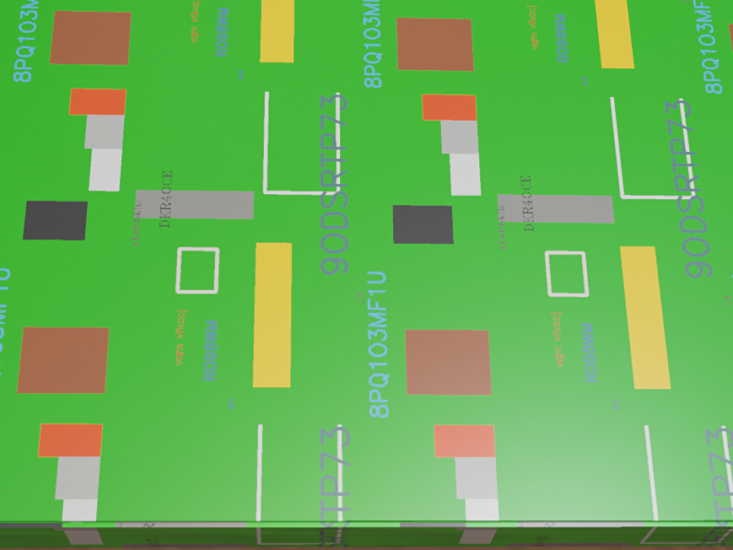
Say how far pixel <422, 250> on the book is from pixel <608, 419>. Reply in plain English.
I'd say 54 millimetres.
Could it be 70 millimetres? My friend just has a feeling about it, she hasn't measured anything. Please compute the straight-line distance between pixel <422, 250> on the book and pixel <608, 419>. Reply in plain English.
Roughly 54 millimetres.
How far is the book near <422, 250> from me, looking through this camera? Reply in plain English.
316 millimetres, roughly.
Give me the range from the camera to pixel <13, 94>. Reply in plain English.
Close to 327 millimetres.
